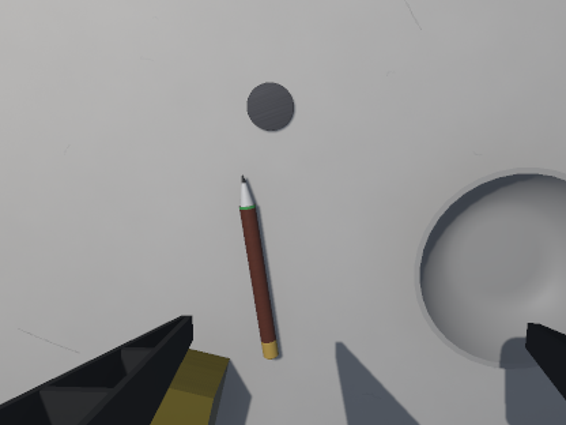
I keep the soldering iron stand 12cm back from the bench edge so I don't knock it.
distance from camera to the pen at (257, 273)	25.8cm
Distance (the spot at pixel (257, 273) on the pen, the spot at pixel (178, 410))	8.3cm
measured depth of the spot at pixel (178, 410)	24.5cm
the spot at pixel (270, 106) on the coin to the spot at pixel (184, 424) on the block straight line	17.7cm
